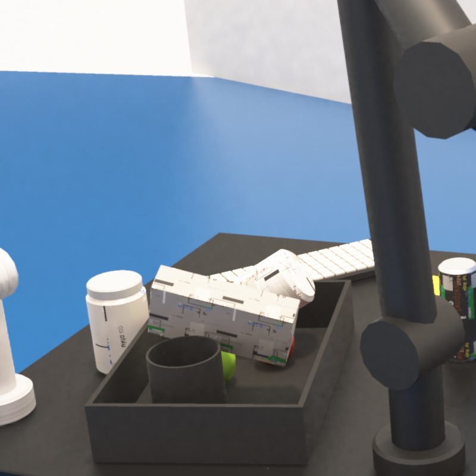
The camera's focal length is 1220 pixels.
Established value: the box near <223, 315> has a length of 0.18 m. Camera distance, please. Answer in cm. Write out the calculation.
True size = 18.0 cm, as given
Endpoints: (150, 297), (293, 333)
Size in the image = sqrt((293 - 150)^2 + (333 - 297)^2) = 147 px
Distance from the camera = focal length * true size / size in the image = 1220 * 18.0 / 147 = 149.4 cm
